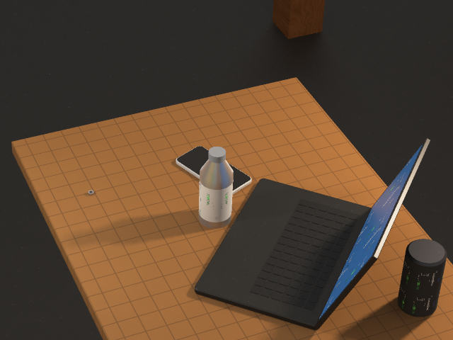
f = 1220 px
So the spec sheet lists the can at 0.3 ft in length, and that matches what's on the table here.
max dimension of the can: 0.3 ft
